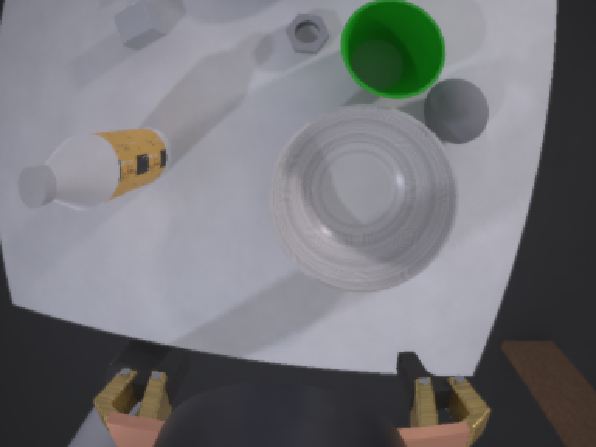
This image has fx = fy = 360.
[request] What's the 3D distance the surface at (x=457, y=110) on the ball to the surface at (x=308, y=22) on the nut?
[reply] 171 mm
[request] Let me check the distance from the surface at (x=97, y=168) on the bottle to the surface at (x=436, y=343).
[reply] 436 mm
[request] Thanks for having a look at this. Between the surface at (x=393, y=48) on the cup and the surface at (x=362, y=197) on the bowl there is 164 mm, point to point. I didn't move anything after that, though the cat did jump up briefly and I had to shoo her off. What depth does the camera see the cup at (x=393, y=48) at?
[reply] 335 mm
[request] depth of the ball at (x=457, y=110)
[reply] 292 mm
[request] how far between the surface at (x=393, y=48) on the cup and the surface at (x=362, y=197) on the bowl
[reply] 164 mm
